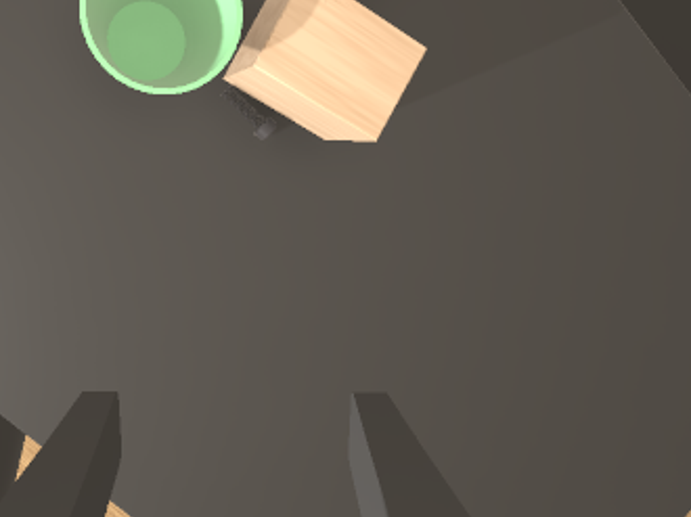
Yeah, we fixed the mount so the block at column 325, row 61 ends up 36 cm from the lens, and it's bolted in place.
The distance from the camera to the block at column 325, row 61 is 36 cm.
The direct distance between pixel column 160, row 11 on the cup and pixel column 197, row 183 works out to 11.2 cm.
